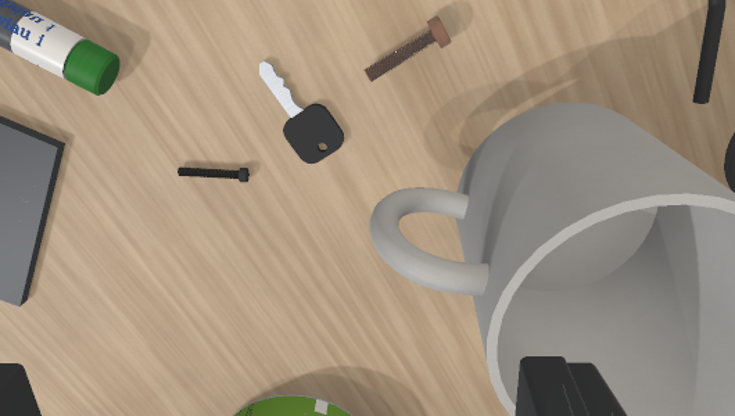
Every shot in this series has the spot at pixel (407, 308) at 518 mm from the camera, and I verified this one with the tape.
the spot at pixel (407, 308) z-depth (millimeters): 518
